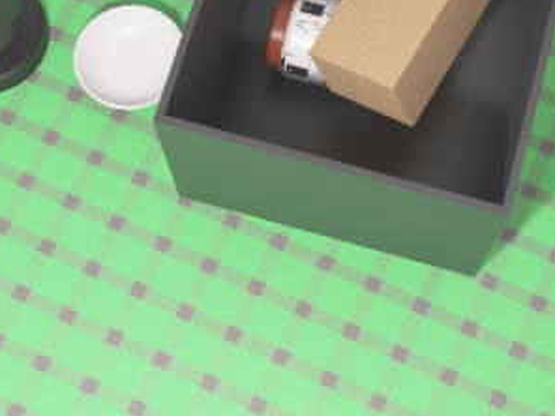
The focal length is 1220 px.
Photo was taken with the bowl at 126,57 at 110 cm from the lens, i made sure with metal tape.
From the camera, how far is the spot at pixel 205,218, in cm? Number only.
106.1
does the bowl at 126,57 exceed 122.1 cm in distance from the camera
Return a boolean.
False
